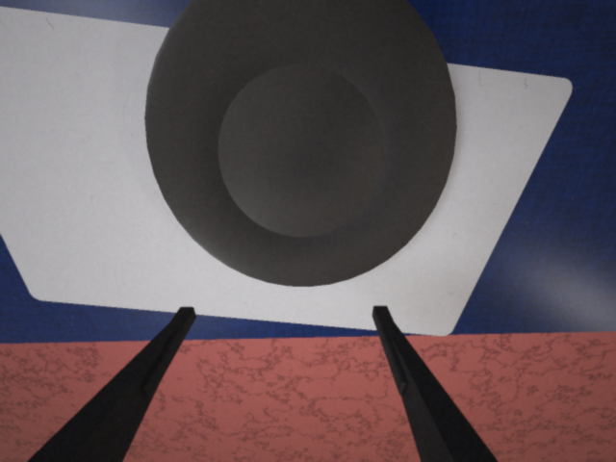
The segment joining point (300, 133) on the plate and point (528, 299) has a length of 30.9 centimetres.
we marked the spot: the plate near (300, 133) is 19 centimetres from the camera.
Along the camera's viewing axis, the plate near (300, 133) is 19 centimetres out.
